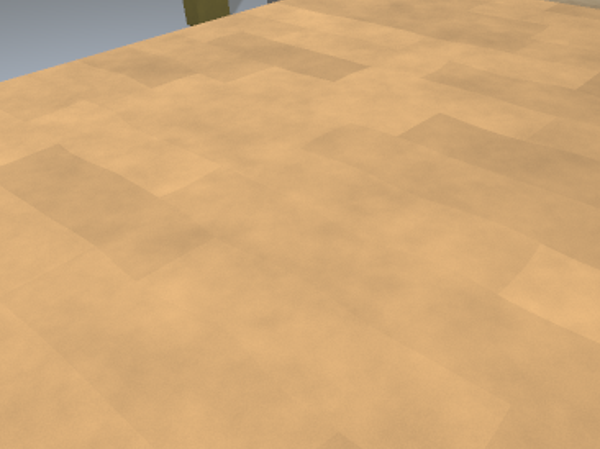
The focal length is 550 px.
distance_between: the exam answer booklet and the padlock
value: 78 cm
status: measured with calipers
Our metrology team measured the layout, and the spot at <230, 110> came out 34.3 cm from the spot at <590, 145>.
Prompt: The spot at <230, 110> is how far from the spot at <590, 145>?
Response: 34.3 cm

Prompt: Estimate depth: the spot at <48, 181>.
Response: 47.7 cm

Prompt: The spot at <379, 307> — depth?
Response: 32.4 cm

